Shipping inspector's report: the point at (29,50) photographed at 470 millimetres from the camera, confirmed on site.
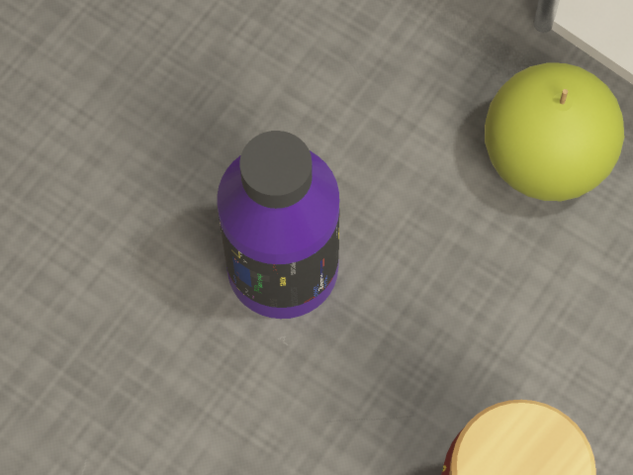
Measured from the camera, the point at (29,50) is 470 millimetres away.
